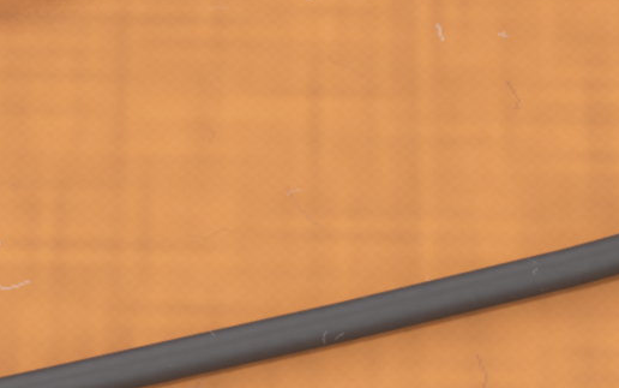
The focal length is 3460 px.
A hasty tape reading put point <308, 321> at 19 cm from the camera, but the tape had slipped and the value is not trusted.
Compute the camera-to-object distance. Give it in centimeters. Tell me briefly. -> Roughly 52.3 cm.
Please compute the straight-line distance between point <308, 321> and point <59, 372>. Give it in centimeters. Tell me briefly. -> Somewhere around 3.9 cm.
